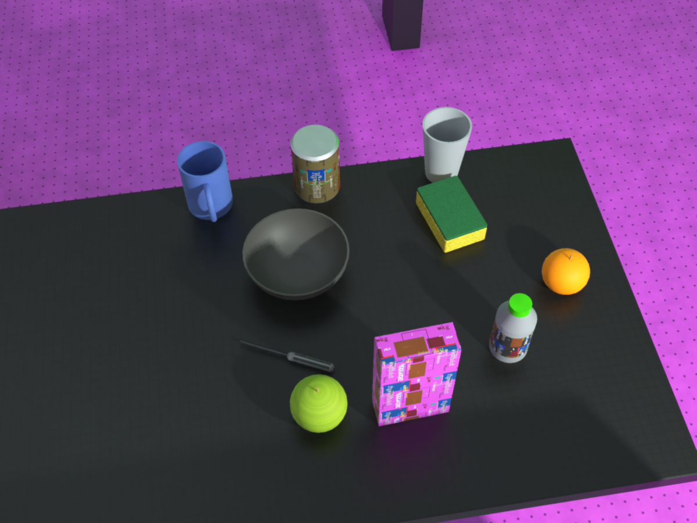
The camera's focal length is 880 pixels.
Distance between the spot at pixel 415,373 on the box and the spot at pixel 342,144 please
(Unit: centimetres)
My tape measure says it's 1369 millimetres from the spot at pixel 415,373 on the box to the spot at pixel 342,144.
136.9cm
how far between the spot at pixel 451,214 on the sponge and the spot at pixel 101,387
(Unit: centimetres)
around 57.1cm
